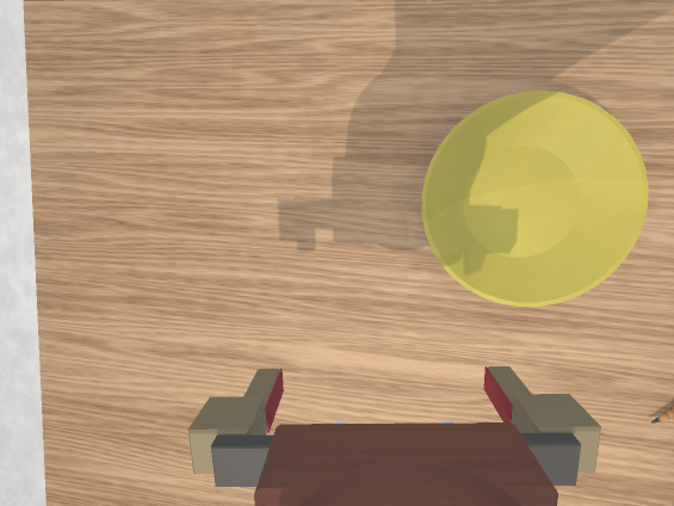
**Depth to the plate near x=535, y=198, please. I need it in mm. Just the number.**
244

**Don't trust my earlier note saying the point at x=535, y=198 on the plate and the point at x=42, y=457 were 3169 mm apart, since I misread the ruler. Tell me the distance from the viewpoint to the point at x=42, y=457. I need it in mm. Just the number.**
1186

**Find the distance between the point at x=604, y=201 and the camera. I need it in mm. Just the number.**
230

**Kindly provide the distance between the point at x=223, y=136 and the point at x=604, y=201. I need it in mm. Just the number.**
280

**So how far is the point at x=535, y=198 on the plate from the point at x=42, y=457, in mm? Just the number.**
1599

